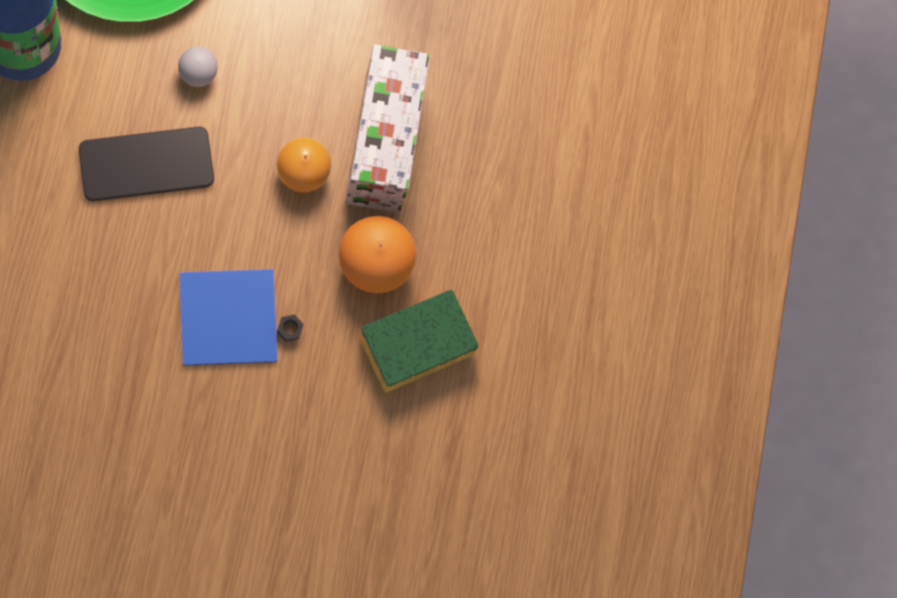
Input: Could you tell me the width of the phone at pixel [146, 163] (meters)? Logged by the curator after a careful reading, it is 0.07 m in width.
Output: 0.07
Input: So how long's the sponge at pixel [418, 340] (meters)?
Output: 0.12
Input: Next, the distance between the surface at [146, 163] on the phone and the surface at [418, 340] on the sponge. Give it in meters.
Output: 0.36
